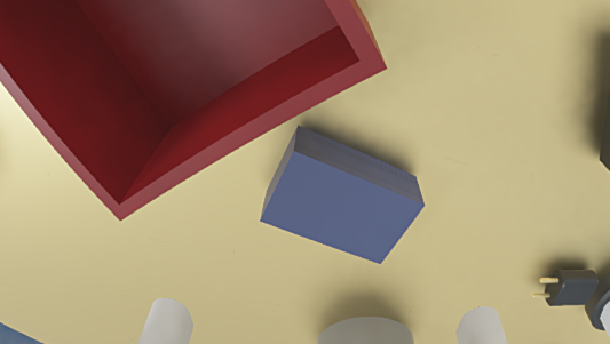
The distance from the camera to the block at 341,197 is 24.1 centimeters.
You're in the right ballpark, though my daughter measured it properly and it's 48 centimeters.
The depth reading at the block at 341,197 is 48 centimeters.
